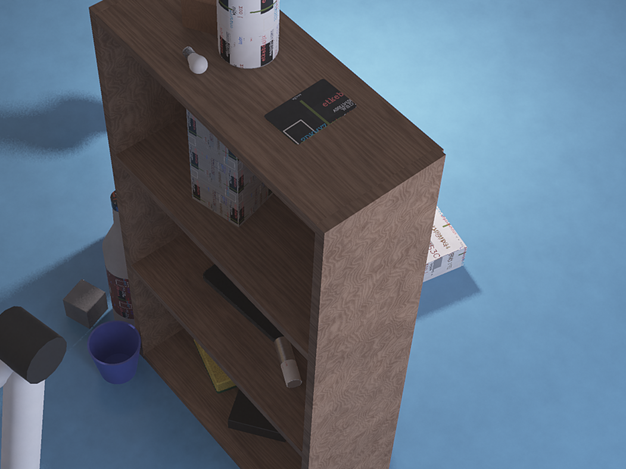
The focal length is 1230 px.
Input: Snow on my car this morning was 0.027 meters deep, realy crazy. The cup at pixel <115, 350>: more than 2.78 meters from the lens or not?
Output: No.
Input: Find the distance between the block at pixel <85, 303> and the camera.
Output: 1.96 meters.
